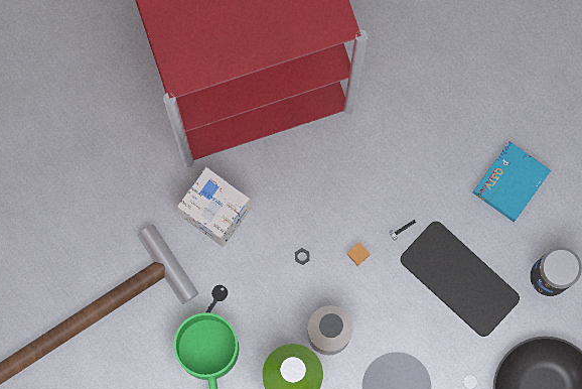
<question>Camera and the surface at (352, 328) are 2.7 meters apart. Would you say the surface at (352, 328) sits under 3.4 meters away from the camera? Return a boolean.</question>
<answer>True</answer>
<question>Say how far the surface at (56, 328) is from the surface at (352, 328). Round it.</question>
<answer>It comes to 0.4 meters.</answer>
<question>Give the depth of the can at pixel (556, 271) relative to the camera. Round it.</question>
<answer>The camera is 2.7 meters from the can at pixel (556, 271).</answer>
